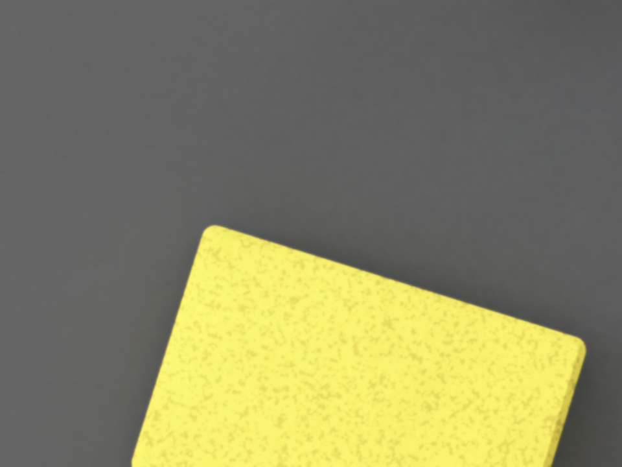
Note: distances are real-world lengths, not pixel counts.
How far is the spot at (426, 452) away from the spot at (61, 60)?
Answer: 136 mm
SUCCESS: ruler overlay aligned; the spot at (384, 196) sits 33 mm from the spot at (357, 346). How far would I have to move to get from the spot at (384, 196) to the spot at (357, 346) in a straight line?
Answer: 33 mm
